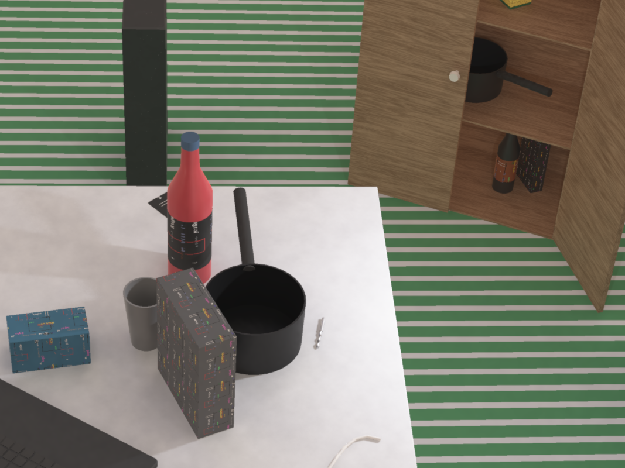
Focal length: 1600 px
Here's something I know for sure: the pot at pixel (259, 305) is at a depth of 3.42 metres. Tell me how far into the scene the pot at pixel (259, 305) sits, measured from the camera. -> 3.42 metres
